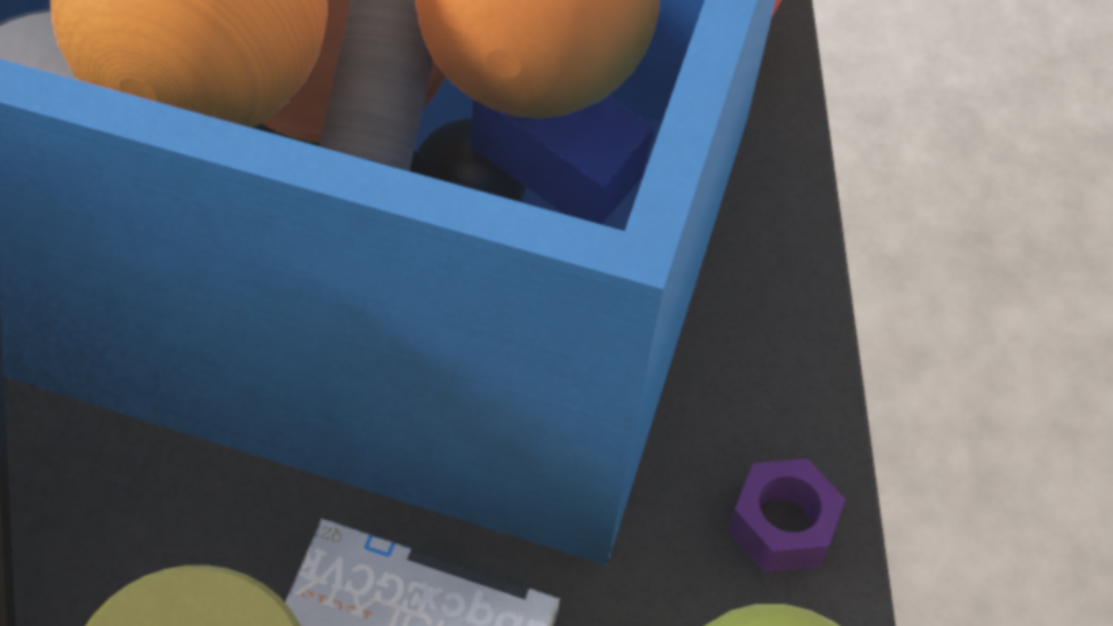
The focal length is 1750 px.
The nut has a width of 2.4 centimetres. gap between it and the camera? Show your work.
True size: about 2.4 cm (given)
Opposite edges: (739, 497), (832, 533)
Size in the image = sqrt((832 - 739)^2 + (533 - 497)^2) = 100 px
Depth = focal length * true size / size in the image = 1750 * 2.4 / 100 = 42.0 cm
